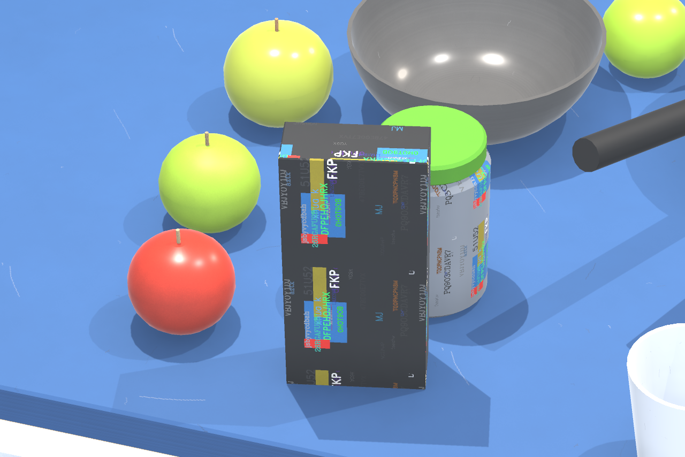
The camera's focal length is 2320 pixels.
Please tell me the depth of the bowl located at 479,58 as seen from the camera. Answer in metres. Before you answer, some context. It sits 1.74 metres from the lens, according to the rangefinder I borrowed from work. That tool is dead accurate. 1.74 metres
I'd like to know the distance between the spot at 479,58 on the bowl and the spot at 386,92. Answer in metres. 0.15 metres
